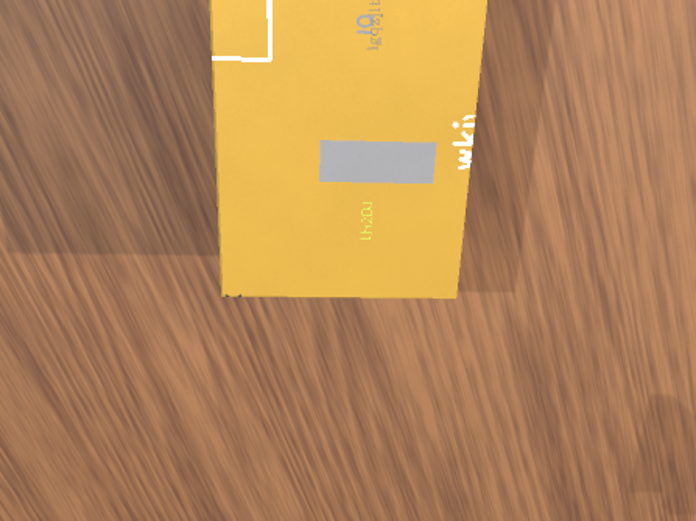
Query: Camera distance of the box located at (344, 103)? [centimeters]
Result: Approx. 31.4 centimetres
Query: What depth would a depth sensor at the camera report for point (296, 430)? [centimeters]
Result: Approx. 44.9 centimetres
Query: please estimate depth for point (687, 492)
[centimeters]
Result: Approx. 47.7 centimetres
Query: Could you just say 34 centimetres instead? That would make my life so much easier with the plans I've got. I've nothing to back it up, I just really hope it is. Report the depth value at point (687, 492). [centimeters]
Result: Approx. 47.7 centimetres
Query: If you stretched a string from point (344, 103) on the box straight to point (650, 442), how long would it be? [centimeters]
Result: Approx. 25.1 centimetres
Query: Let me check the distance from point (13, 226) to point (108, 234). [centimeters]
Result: Approx. 3.8 centimetres
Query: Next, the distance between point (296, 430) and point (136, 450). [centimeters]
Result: Approx. 7.7 centimetres
